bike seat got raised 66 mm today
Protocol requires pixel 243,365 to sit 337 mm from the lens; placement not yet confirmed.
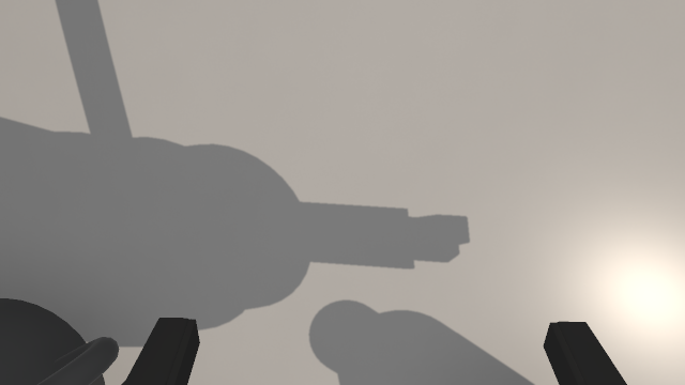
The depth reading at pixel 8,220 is 227 mm.
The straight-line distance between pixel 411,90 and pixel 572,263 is 91 mm.
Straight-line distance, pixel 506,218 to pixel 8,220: 206 mm.
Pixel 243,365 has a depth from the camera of 226 mm.
